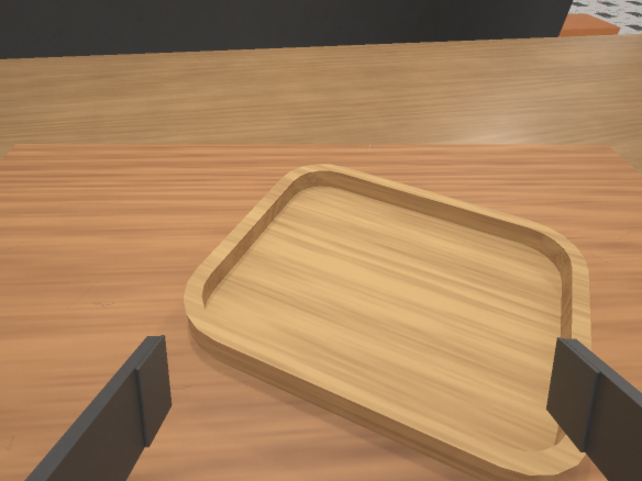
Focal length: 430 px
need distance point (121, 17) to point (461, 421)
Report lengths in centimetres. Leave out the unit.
59.4
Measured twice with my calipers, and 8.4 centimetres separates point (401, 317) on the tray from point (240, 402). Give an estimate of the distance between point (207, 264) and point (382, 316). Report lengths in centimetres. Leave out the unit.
8.8
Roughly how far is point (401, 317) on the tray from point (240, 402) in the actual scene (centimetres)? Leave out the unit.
8.4
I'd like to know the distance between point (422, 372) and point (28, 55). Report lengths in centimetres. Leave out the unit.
66.5
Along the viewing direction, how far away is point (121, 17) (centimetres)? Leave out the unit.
58.3
